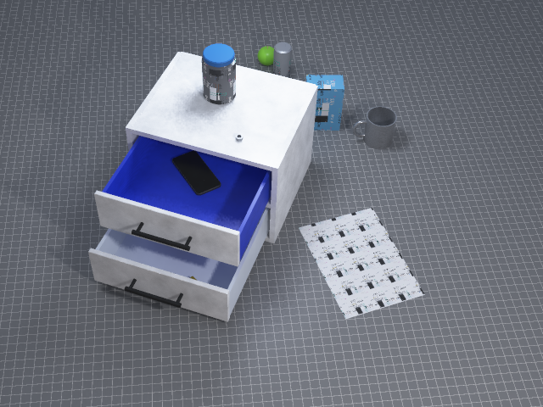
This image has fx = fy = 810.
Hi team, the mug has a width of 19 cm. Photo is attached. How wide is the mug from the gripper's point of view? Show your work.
True size = 19.0 cm (as stated)
So the width is 19.0 cm.
